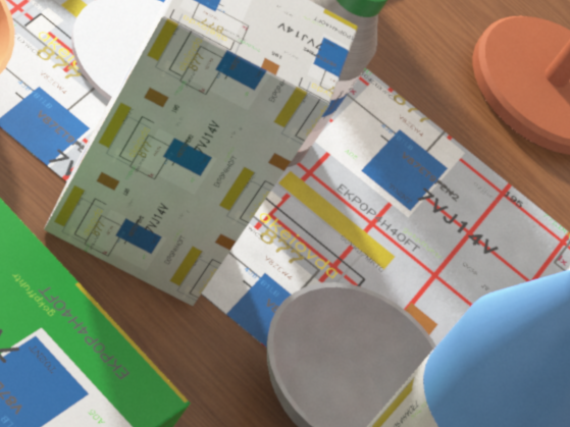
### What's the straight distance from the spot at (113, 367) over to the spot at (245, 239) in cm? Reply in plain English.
~15.7 cm

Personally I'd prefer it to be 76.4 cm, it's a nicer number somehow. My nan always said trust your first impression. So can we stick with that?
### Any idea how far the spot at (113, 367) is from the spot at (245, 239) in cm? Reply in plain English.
It comes to 15.7 cm.

